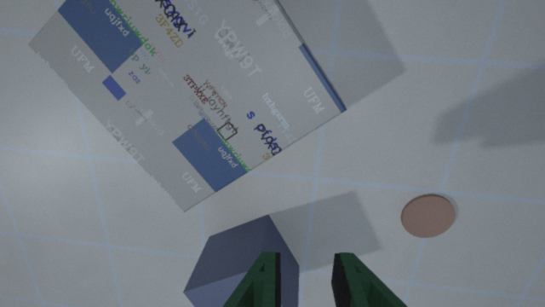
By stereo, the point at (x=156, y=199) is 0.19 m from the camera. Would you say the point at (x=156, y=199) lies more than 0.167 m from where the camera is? Yes.
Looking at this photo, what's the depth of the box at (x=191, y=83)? 0.129 m.
